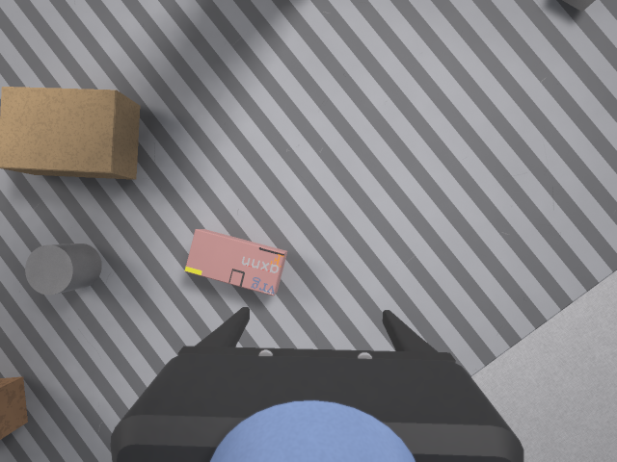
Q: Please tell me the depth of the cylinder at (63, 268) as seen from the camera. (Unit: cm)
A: 25.1 cm.
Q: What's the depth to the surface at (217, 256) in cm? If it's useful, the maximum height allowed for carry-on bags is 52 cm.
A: 25.6 cm, roughly.
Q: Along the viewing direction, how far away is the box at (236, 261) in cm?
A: I'd estimate 25.5 cm.
